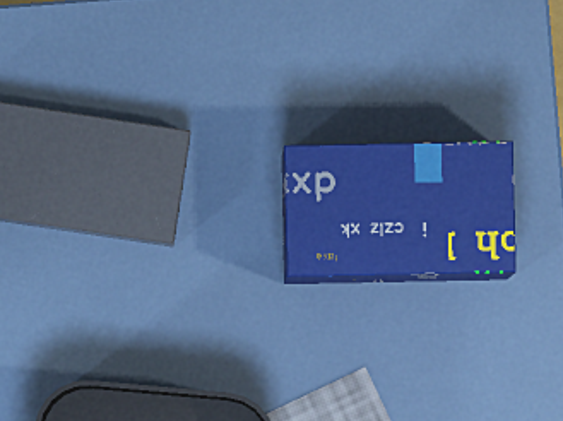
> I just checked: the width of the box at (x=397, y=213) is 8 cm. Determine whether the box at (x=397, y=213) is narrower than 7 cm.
No
